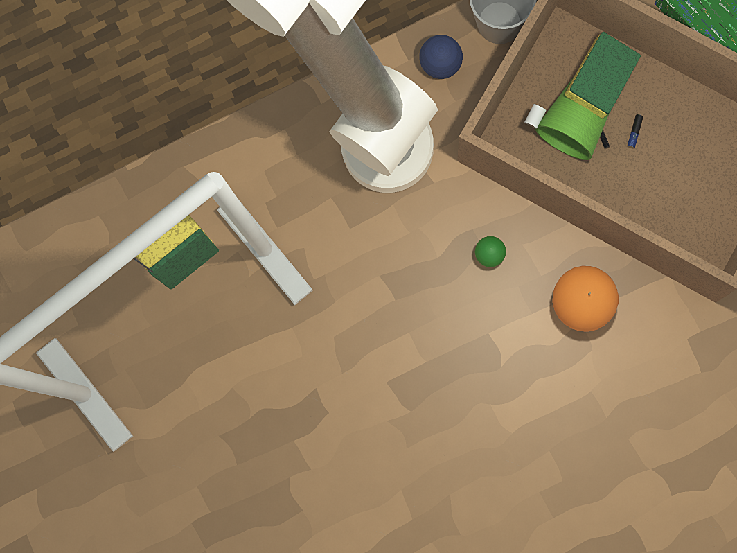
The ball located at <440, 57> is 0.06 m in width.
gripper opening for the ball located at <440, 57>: 0.06 m
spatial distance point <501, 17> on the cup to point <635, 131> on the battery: 0.26 m
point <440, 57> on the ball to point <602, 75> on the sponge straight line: 0.23 m
